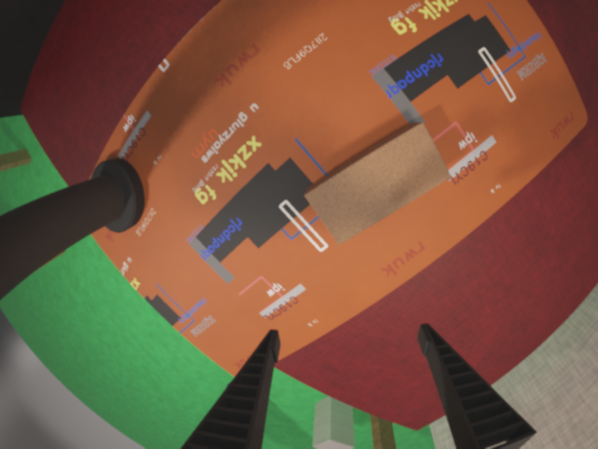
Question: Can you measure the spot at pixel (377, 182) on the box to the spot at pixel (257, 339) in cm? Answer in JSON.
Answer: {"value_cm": 25.3}

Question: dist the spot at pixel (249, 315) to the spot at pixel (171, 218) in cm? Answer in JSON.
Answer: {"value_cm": 15}

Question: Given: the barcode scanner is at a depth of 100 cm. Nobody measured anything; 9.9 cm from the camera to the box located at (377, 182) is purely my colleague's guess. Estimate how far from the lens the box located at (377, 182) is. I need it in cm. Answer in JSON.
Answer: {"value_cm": 21}

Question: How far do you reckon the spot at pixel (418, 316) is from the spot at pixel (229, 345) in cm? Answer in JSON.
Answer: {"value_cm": 25.7}

